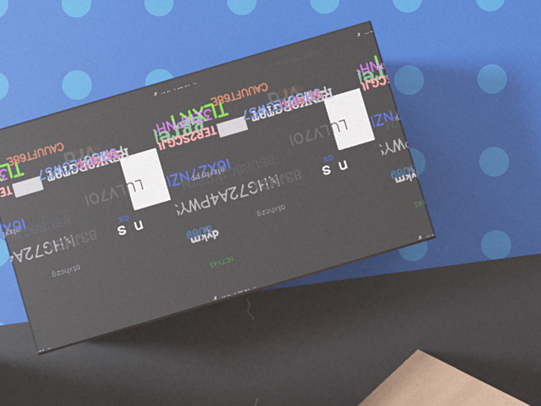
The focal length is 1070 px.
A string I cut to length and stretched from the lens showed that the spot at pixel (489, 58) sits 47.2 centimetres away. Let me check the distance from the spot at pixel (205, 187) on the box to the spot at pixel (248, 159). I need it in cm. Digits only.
1.9
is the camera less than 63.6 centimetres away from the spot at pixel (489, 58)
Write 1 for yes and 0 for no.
1
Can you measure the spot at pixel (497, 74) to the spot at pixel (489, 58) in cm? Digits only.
0.8
